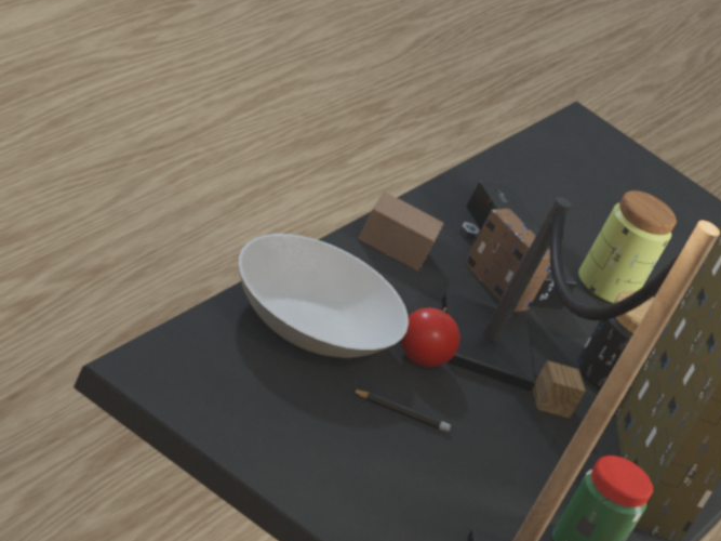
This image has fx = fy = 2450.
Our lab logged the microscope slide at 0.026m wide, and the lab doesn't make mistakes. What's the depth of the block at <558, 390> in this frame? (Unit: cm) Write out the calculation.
True span ≈ 4.9 cm
Opposite edges: (536, 383), (581, 395)
Span in the image = √((581 − 536)² + (395 − 383)²) = 47 px
Depth = focal length × true span ÷ span in the image = 2450 × 4.9 ÷ 47 = 255.4 cm
